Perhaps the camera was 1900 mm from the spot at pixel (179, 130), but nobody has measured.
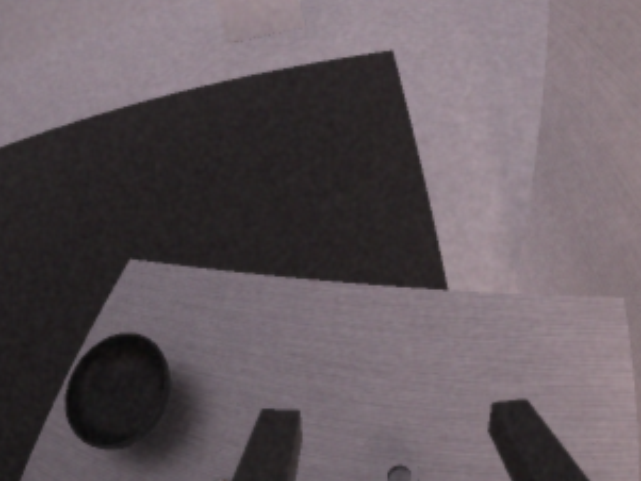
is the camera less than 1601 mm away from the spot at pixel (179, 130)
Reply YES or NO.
YES
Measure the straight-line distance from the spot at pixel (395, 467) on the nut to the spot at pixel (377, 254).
about 203 mm
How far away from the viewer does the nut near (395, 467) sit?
about 284 mm
